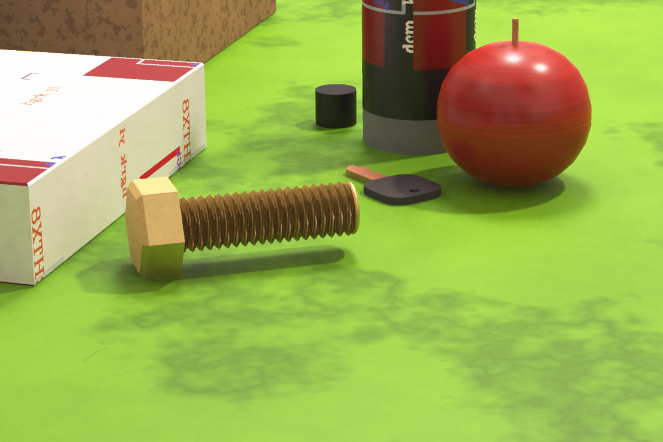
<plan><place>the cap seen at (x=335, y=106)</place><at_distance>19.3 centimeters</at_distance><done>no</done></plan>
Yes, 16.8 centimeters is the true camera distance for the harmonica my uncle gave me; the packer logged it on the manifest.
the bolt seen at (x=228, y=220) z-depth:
71.4 centimeters
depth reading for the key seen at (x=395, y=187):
79.9 centimeters
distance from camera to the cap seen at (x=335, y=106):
88.5 centimeters
